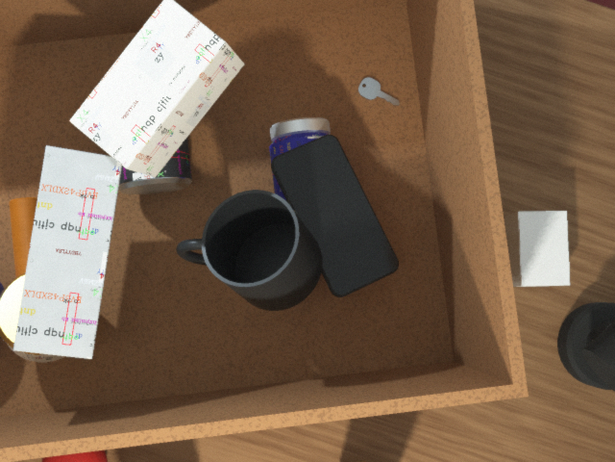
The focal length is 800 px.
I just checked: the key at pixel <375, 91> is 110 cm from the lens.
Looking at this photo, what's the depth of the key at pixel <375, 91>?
It's 110 cm away.
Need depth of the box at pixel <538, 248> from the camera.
Depth: 102.9 cm.
